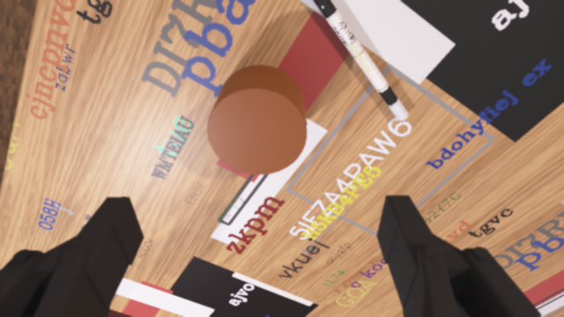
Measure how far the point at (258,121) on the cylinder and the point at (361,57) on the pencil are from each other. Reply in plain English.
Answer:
Measured in 3D, the distance from the point at (258,121) on the cylinder to the point at (361,57) on the pencil is 7.2 cm.
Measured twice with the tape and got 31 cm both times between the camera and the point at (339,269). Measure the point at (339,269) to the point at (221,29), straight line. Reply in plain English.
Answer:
Between the point at (339,269) and the point at (221,29), the distance is 23.2 cm.
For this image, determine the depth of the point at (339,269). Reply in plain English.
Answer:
The z-distance from the camera to the point at (339,269) is 31 cm.
